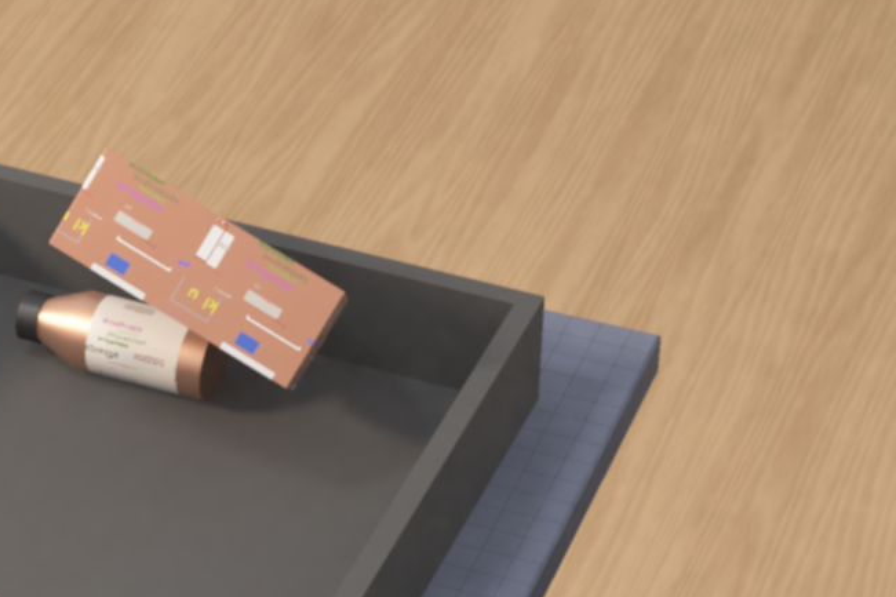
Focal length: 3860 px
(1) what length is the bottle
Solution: 0.13 m
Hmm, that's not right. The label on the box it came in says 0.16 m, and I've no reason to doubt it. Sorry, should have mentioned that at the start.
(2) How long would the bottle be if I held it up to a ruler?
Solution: 0.16 m
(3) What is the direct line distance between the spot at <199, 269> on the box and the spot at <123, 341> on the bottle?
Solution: 0.15 m
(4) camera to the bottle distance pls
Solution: 2.82 m
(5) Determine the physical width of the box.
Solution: 0.08 m
